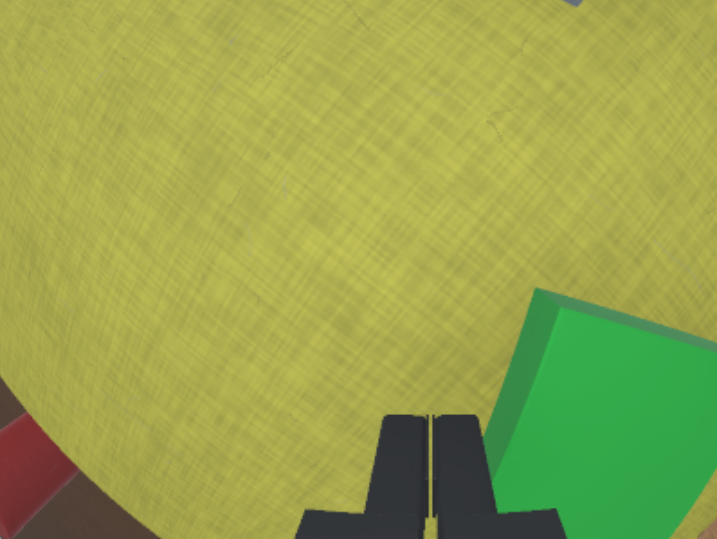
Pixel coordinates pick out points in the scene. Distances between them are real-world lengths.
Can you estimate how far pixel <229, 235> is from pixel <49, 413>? The distance is about 16.7 cm.
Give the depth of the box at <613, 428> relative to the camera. Its depth is about 8.8 cm.
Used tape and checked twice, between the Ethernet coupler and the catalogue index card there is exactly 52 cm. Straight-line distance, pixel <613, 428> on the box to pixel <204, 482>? Close to 16.6 cm.
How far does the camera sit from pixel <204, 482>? Roughly 14.8 cm from the viewpoint.
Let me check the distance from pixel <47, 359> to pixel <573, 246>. The distance is about 24.2 cm.
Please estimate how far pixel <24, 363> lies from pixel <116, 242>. I'd say 11.6 cm.
